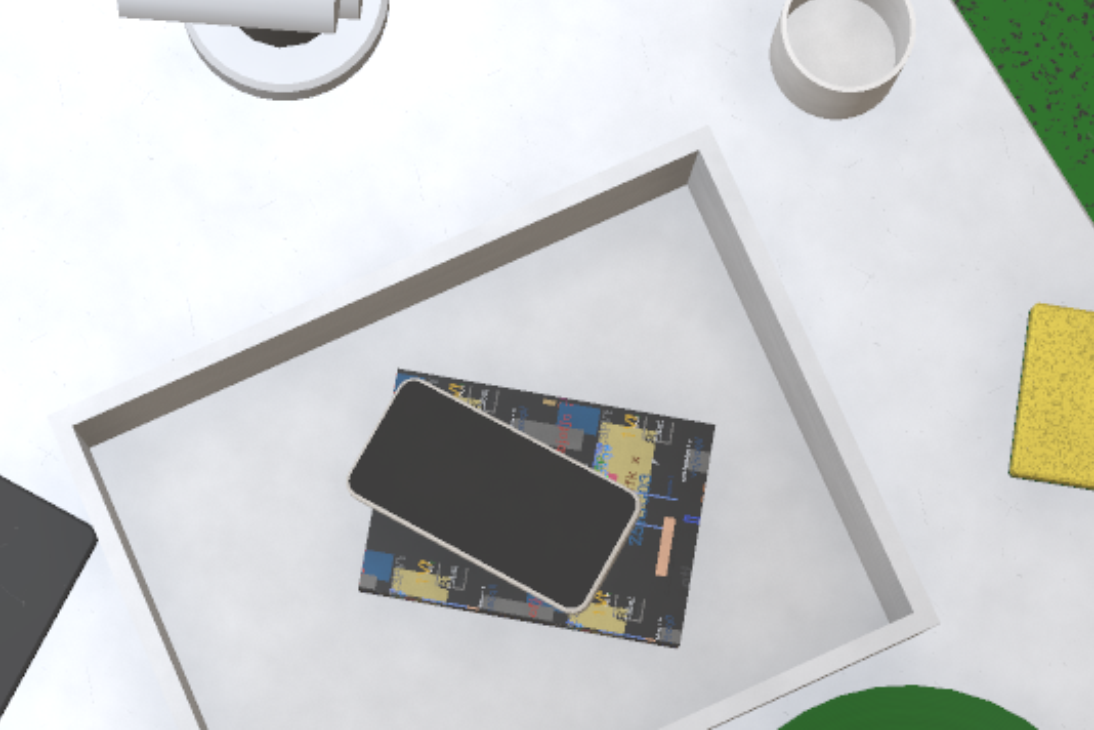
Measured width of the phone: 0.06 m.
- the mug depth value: 1.93 m
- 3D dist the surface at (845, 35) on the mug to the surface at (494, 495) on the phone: 0.28 m
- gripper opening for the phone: 0.06 m
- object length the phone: 0.13 m
